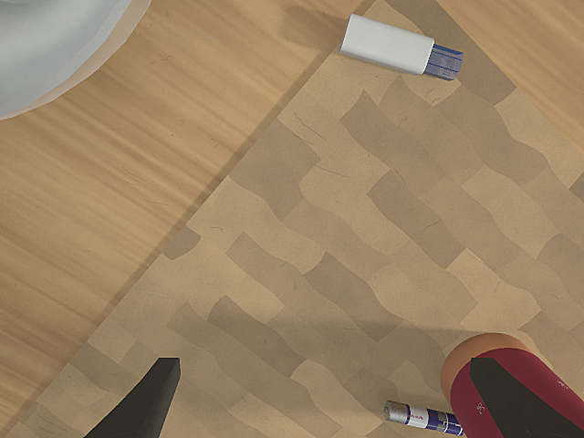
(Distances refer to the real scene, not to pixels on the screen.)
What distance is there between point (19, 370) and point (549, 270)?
Just about 29.6 centimetres.
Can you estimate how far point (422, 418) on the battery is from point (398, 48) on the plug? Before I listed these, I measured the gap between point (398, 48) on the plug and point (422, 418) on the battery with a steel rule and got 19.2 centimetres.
Based on your figure, 19.2 centimetres.
